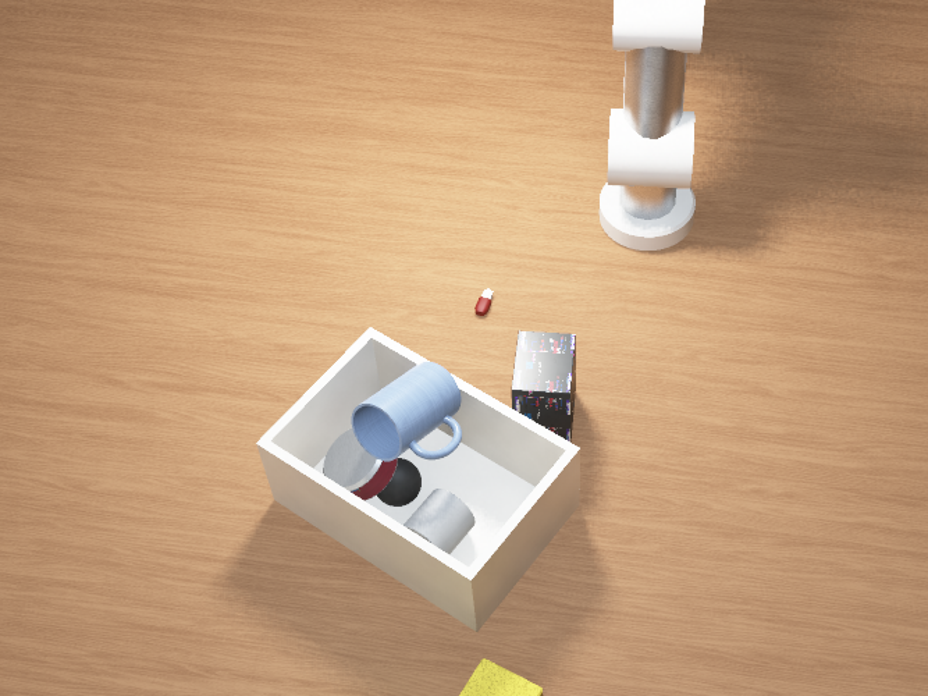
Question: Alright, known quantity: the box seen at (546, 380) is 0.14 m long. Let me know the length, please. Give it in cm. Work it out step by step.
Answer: Real size ≈ 14.0 cm (as stated)
There's nothing to calculate: the length is 14.0 cm.
